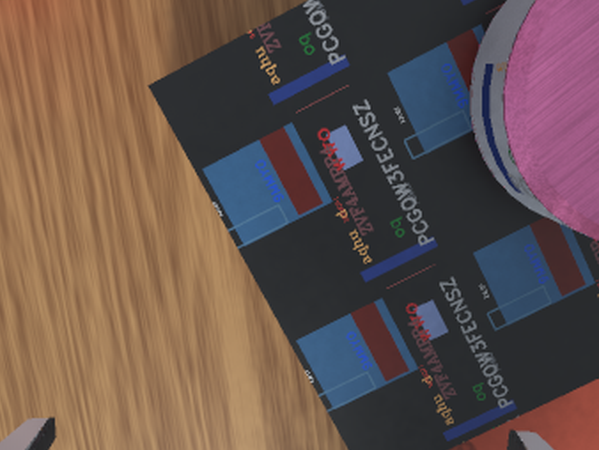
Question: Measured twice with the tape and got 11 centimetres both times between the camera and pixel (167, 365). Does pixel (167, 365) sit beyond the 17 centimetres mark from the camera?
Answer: No

